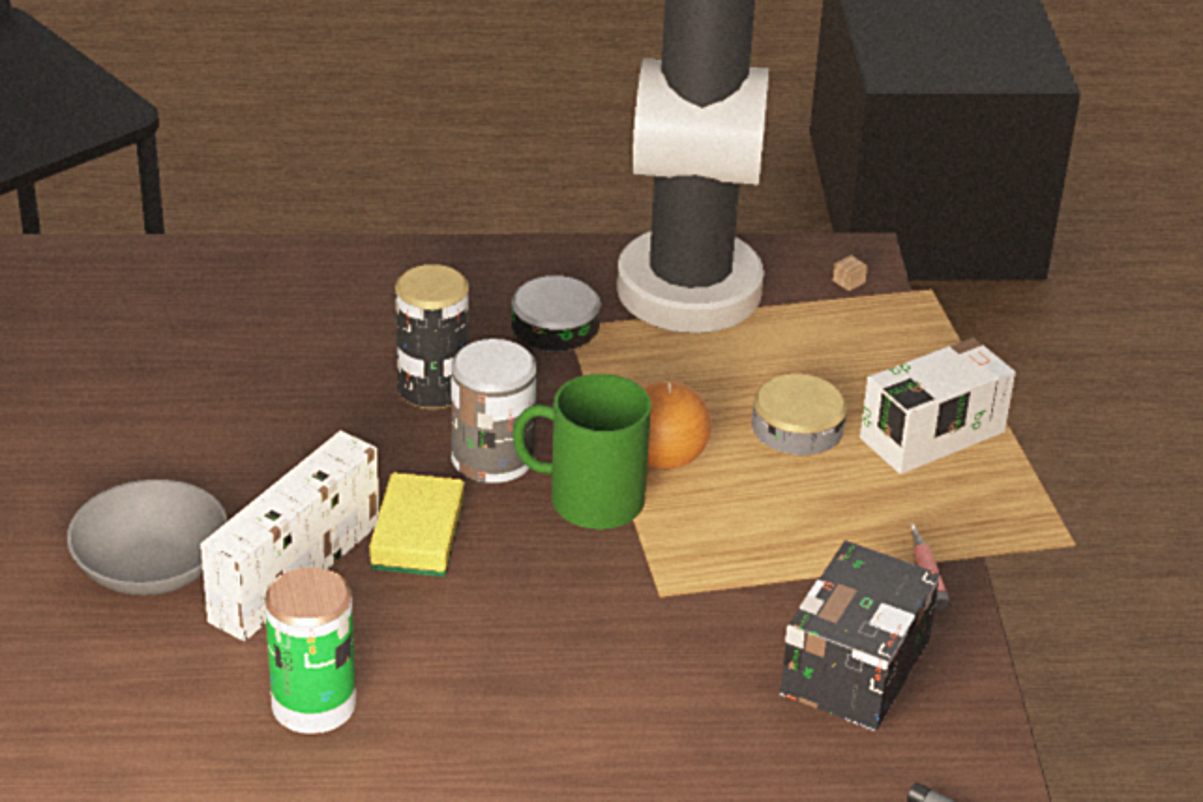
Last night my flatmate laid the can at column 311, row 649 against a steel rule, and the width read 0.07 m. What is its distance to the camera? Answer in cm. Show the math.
True size ≈ 7.0 cm (given)
Edge pixels: (269, 652), (353, 648)
Size in pixels = √((353 - 269)² + (652 - 648)²) = 84 px
Focal length ≈ 2340 px
Depth = focal length × true size / size in pixels = 2340 × 7.0 / 84 = 195.0 cm
